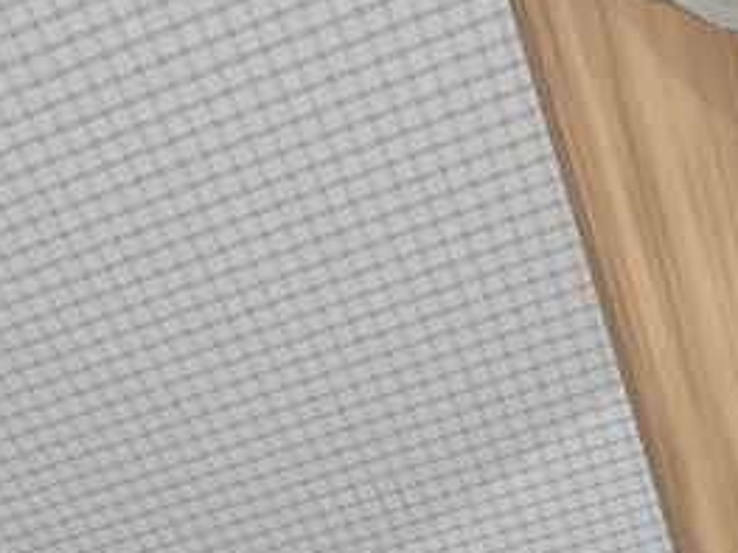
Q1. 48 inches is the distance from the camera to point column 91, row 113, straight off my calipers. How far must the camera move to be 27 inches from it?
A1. That would be 21 inches.

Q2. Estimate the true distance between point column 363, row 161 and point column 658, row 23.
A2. It comes to 42 inches.

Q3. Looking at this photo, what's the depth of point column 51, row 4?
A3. The camera is 46 inches from point column 51, row 4.

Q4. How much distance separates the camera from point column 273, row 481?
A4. That's 55 inches.

